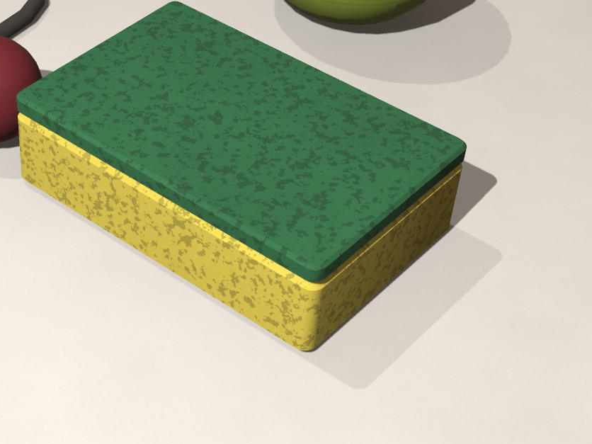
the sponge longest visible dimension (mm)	113
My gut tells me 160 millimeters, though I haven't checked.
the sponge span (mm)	113
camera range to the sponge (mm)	357
